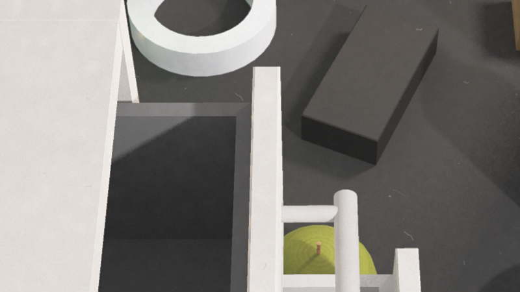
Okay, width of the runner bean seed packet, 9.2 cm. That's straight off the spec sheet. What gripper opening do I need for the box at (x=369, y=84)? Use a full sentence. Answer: Measured across, the box at (x=369, y=84) comes to 6 cm.
